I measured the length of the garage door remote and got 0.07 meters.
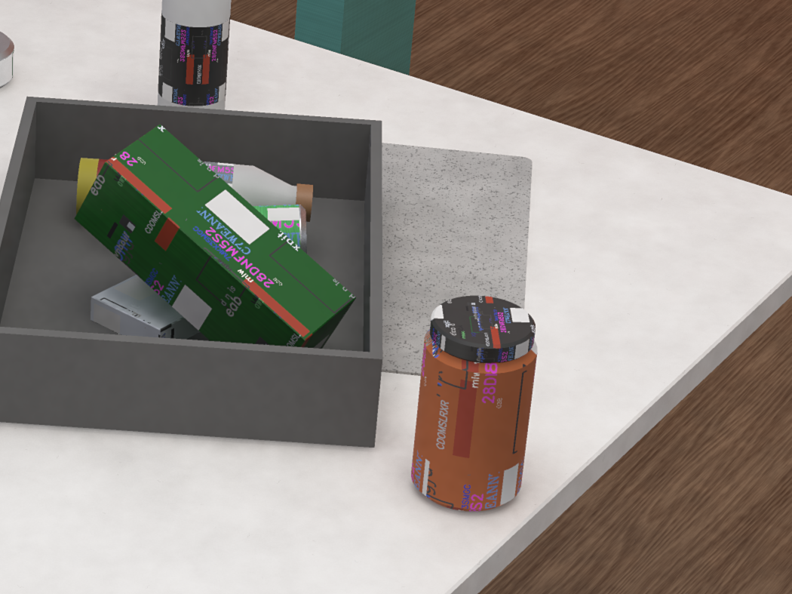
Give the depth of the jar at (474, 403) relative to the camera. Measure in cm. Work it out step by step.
True span ≈ 15.2 cm
Endpoints: (462, 510), (486, 296)
Span in pixels = √((486 - 462)² + (510 - 296)²) = 215 px
Focal length ≈ 2830 px
Distance = focal length × true span / span in pixels = 2830 × 15.2 / 215 = 200.1 cm
